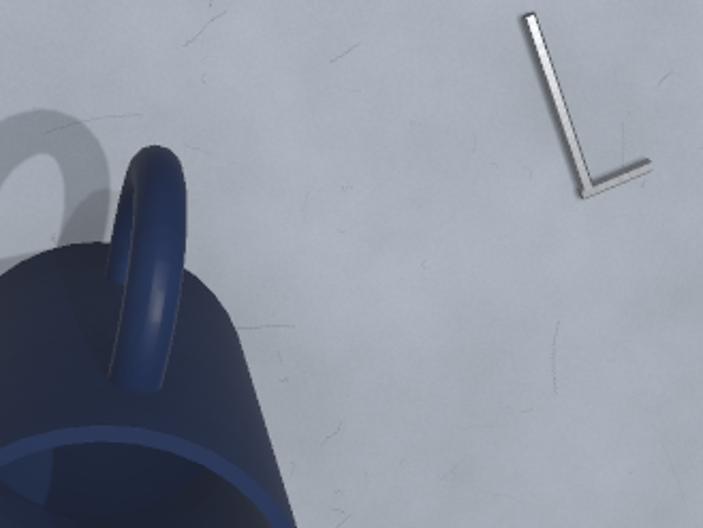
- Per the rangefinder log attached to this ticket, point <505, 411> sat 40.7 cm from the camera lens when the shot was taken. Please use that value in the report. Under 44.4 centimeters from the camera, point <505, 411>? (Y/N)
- Y.
